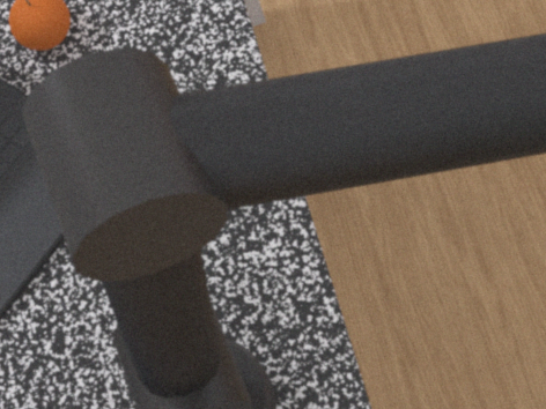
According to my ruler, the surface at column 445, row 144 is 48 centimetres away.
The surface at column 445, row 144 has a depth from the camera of 48 centimetres.
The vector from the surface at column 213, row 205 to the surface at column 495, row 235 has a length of 91.1 centimetres.
